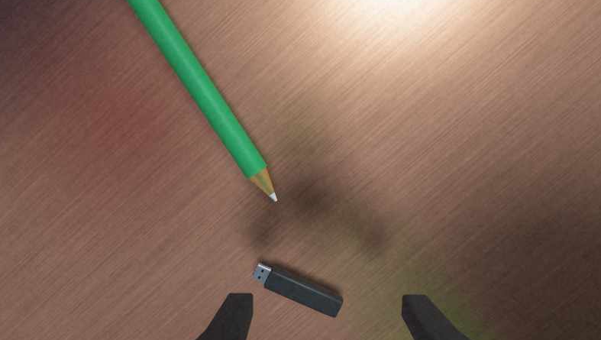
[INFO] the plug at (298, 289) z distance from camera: 15.4 cm.
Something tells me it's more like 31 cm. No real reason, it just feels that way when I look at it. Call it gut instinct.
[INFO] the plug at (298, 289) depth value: 15.4 cm.
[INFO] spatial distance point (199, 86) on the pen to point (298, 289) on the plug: 10 cm.
